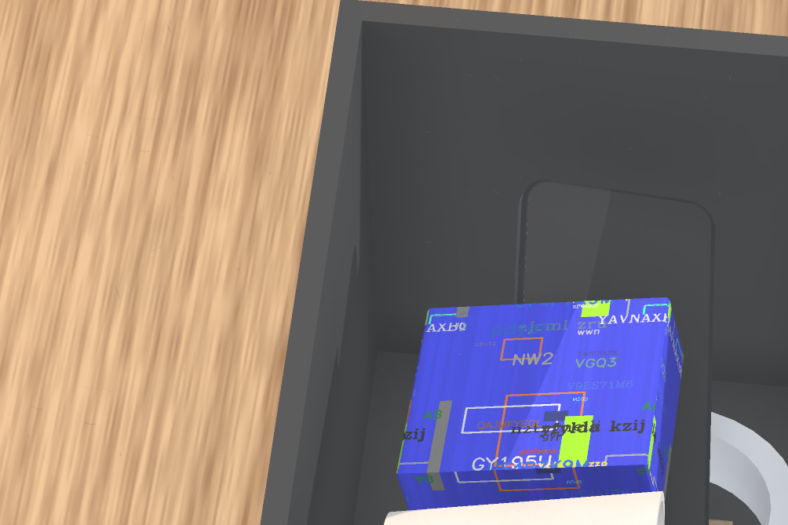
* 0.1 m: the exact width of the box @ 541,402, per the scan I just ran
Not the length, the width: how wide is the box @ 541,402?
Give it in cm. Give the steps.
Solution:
True span = 10.0 cm (given)
No estimate is needed, so the answer is 10.0 cm.
